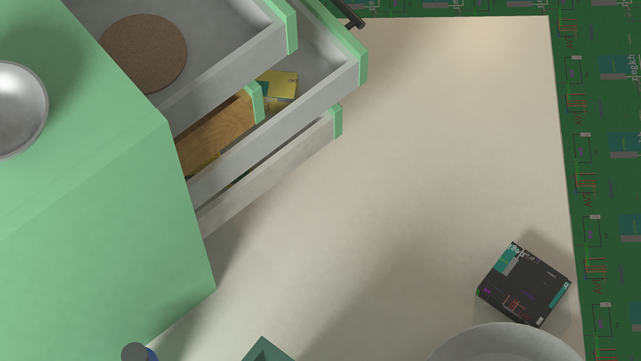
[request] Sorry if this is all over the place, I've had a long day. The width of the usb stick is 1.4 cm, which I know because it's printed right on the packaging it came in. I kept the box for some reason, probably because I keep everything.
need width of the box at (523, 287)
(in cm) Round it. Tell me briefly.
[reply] I'd say 9 cm.
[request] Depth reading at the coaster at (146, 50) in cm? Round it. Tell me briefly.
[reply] I'd estimate 115 cm.
